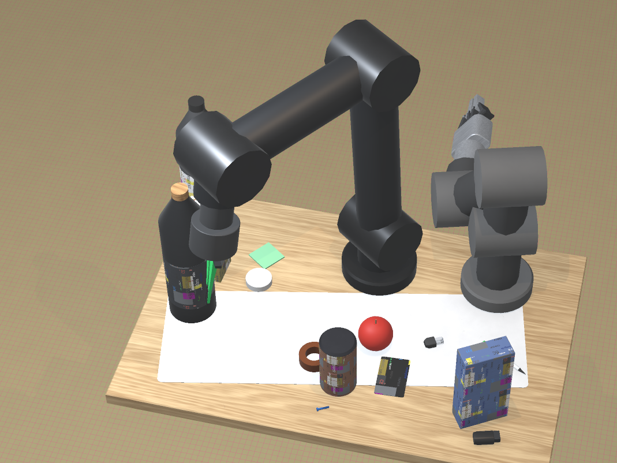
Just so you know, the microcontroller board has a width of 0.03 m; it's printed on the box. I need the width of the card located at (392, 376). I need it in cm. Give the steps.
Depth ≈ 277.7 cm
Endpoints: (377, 374), (406, 379)
Span in the image = √((406 − 377)² + (379 − 374)²) = 29 px
Focal length ≈ 1540 px
Real span = depth × span in the image / focal length = 277.7 × 29 / 1540 = 5.2 cm
